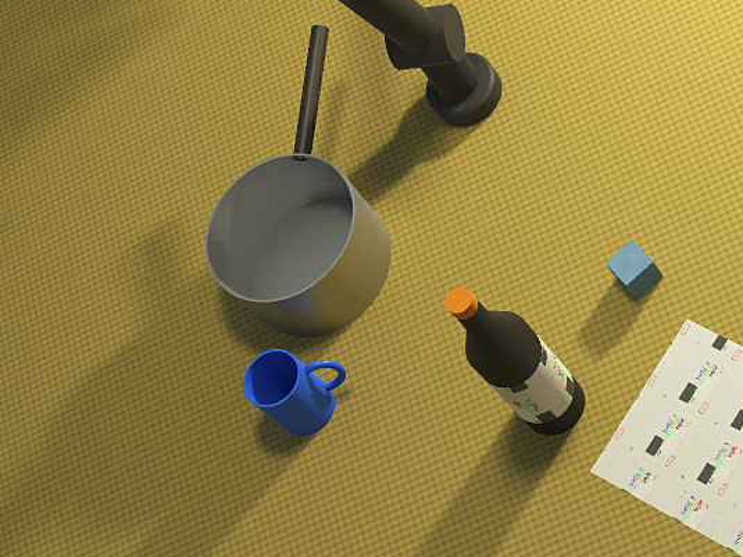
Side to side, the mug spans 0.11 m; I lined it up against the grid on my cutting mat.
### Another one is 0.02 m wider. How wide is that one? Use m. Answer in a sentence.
Going by the figure you gave, it's 0.13 m.

